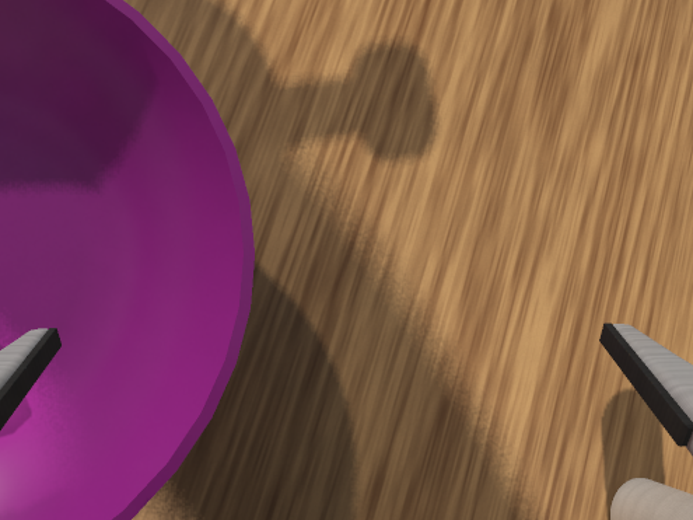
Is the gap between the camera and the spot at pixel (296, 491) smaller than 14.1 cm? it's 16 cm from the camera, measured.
no
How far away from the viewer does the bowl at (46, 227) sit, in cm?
14.4 cm
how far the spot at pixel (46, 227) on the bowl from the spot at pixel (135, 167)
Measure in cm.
2.9 cm
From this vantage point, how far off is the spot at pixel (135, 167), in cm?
14.6 cm
